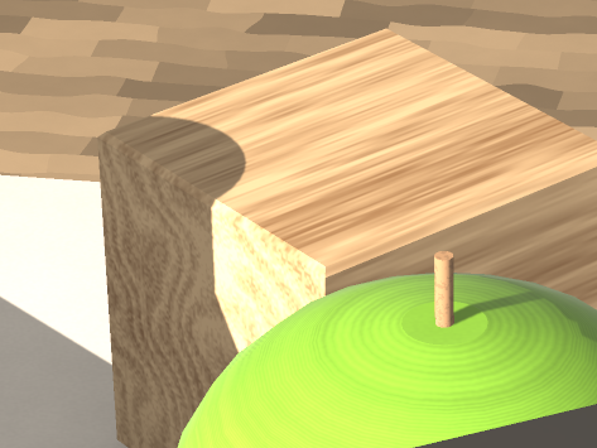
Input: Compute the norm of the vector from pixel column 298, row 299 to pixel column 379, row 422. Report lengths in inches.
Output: 2.7 inches
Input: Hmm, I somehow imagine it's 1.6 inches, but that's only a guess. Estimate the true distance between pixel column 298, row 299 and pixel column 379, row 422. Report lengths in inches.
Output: 2.7 inches
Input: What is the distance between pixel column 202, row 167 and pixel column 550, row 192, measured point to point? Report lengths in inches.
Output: 2.1 inches
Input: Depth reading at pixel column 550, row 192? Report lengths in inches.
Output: 22 inches
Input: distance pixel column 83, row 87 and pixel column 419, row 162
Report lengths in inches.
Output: 69.9 inches
